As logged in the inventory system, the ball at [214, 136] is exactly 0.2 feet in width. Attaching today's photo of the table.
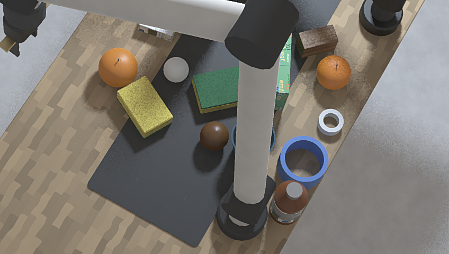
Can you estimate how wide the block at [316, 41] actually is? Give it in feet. 0.2
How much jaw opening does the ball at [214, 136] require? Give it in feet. 0.2
